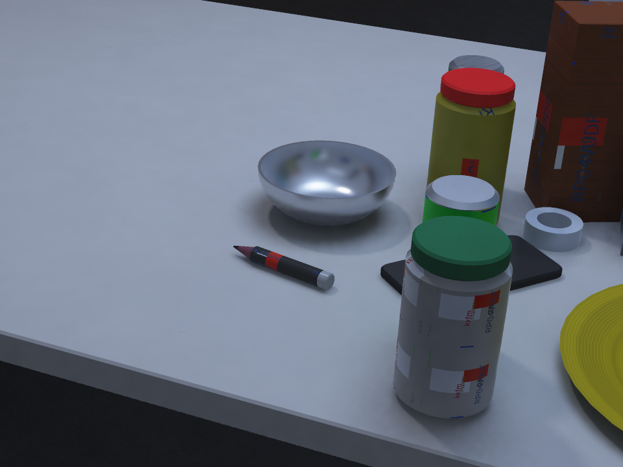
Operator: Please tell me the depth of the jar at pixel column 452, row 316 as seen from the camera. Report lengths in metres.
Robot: 0.656
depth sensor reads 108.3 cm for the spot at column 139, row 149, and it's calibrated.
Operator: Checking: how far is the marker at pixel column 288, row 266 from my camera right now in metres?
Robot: 0.856
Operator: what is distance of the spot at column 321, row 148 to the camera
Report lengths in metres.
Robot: 1.008
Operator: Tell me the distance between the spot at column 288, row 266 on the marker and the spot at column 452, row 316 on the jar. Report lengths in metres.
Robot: 0.231
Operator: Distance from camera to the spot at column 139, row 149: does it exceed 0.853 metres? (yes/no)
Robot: yes
